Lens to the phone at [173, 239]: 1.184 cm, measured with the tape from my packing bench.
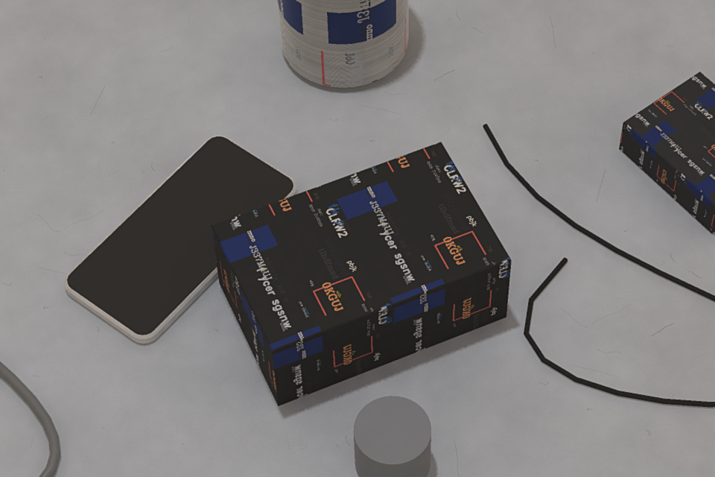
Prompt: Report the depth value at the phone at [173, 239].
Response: It looks closer to 1.184 metres, so I'd double-check that 1.184 cm.

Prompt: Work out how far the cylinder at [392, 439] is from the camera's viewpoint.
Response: 1.063 metres

